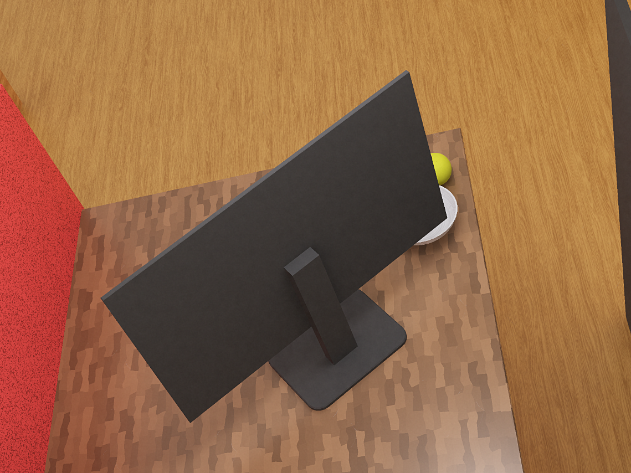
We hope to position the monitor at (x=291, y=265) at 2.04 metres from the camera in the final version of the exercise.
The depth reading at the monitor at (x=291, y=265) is 1.67 metres.
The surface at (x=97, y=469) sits 1.86 metres from the camera.
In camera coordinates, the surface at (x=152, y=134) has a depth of 3.66 metres.
